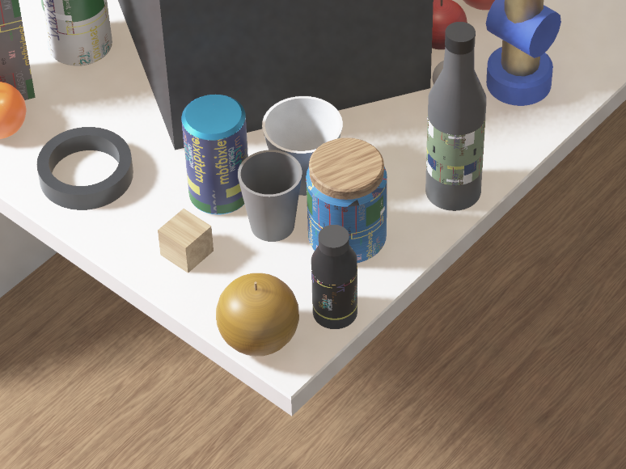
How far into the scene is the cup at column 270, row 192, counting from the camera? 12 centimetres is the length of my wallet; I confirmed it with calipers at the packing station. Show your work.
Physical size ≈ 9.4 cm
Opposite edges: (260, 238), (273, 149)
Size in pixels = √((273 − 260)² + (238 − 149)²) = 90 px
Focal length ≈ 1920 px
Distance from the camera = focal length × physical size ÷ size in pixels = 1920 × 9.4 ÷ 90 = 200.5 cm
